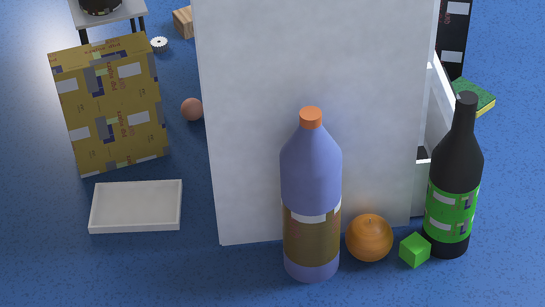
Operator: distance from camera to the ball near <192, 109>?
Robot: Approx. 1.568 m
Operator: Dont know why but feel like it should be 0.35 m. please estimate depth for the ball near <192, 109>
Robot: Approx. 1.568 m
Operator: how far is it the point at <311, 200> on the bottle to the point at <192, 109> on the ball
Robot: Approx. 0.459 m
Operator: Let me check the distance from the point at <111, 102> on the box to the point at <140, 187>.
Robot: Approx. 0.16 m
